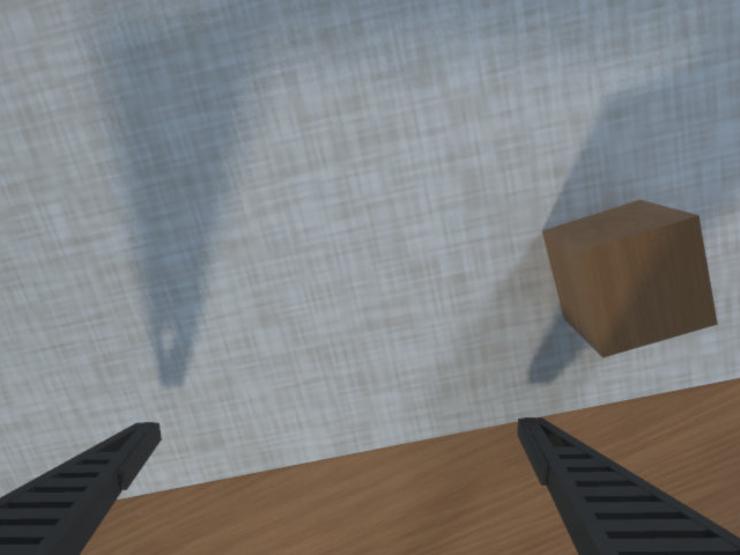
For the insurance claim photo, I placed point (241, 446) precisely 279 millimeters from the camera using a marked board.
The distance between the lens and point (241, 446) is 279 millimeters.
